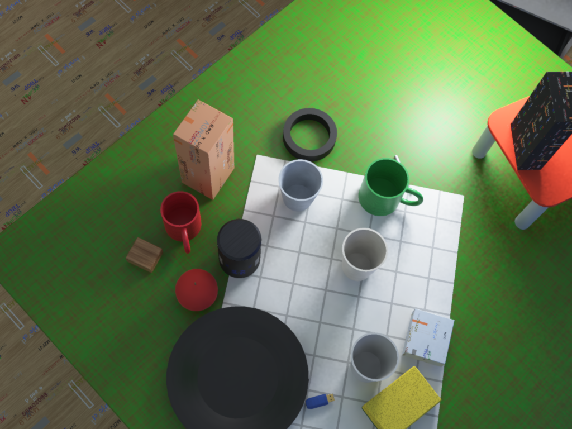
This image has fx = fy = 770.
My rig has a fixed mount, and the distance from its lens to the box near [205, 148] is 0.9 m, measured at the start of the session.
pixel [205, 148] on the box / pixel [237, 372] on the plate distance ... 0.28 m.
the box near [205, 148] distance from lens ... 0.9 m.
